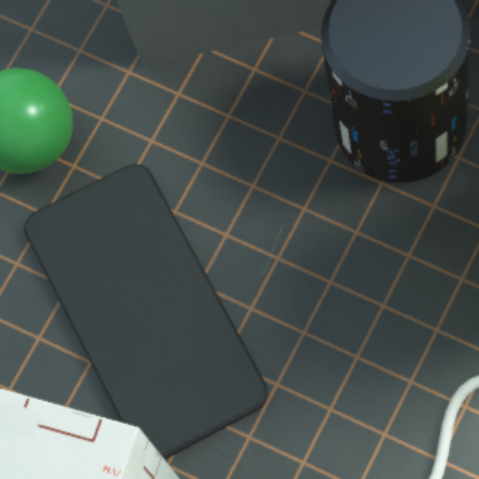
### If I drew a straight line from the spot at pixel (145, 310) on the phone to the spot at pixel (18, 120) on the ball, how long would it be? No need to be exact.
0.12 metres

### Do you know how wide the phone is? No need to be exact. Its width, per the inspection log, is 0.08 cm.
I think there's been a mix-up: it looks like 0.08 metres, not 0.08 cm.

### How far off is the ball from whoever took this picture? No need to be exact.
0.8 metres

